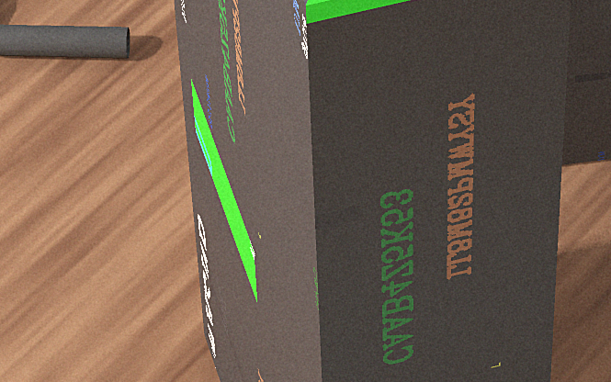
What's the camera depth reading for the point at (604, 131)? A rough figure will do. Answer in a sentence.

The distance between the lens and the point at (604, 131) is 23 inches.

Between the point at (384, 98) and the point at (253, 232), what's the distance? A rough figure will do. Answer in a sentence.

A straight line from the point at (384, 98) to the point at (253, 232) would be 3 inches long.

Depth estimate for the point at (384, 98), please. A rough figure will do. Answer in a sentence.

In camera coordinates, the point at (384, 98) has a depth of 16 inches.

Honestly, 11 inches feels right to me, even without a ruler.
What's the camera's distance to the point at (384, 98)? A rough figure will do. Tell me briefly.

The camera depth at the point at (384, 98) is 16 inches.

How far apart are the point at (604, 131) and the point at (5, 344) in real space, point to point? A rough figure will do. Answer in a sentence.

Going straight from the point at (604, 131) to the point at (5, 344) covers 5 inches.

